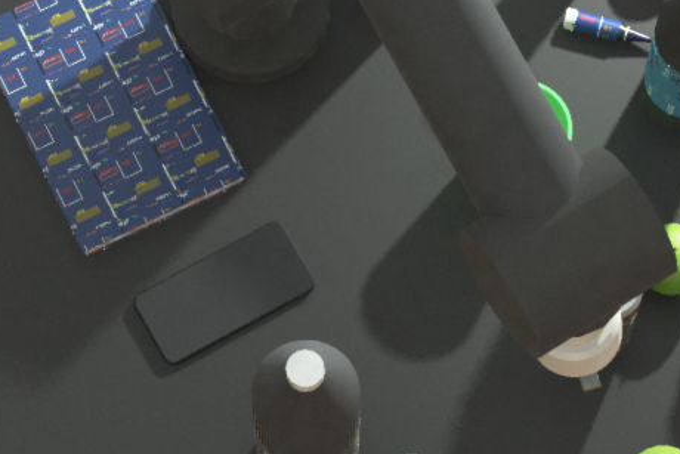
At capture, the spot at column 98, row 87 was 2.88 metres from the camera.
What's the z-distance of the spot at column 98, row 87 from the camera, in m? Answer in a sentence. The distance from the camera to the spot at column 98, row 87 is 2.88 metres.
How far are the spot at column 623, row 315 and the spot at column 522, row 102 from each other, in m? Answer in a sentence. A straight line from the spot at column 623, row 315 to the spot at column 522, row 102 would be 0.47 metres long.
